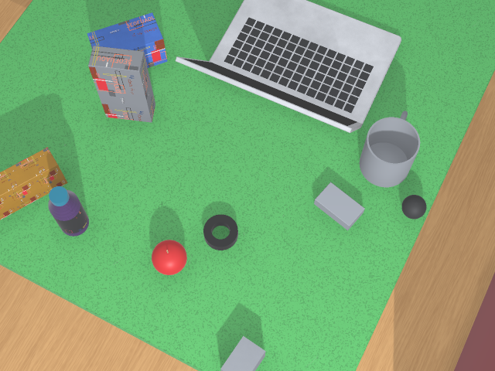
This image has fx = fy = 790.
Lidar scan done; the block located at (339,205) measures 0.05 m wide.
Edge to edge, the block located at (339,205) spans 0.05 m.
